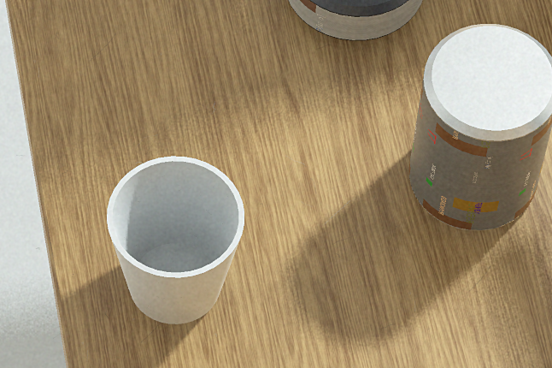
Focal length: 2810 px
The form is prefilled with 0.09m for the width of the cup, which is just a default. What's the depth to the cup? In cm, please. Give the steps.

Actual size ~ 7.1 cm
Edge pixels: (119, 258), (243, 215)
Apparent size = sqrt((243 - 119)**2 + (258 - 215)**2) = 131 px
Distance = focal length * actual size / apparent size = 2810 * 7.1 / 131 = 152.3 cm
